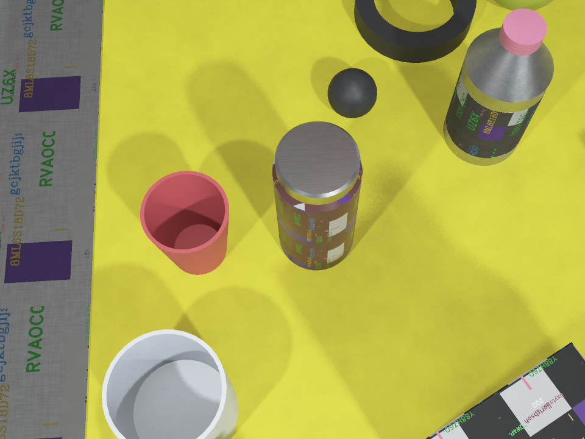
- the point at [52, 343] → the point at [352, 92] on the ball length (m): 0.785
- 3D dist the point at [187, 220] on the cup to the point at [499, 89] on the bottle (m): 0.265
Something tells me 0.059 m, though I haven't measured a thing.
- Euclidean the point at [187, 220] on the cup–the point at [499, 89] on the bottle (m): 0.265
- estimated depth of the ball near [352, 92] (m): 0.661
